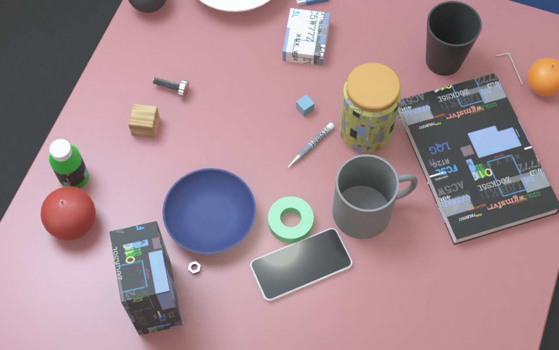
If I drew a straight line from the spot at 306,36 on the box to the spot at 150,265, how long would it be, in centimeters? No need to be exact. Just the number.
50
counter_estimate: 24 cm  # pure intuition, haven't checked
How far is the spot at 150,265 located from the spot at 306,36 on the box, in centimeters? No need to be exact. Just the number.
50
